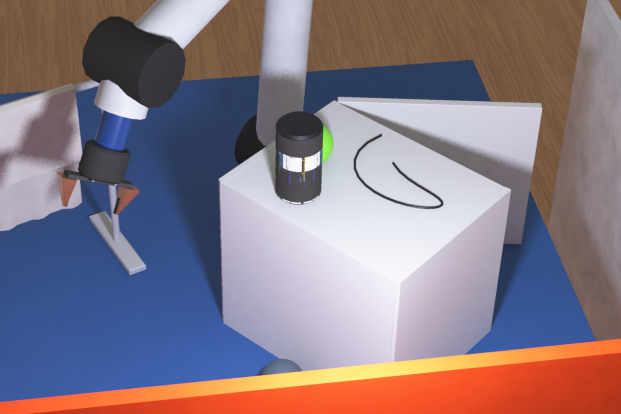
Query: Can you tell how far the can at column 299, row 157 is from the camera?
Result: 1.94 m.
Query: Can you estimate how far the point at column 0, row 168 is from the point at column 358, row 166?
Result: 0.54 m.
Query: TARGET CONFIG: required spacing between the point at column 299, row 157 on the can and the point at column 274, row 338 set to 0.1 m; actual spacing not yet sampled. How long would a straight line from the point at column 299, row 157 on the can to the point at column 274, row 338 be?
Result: 0.34 m.
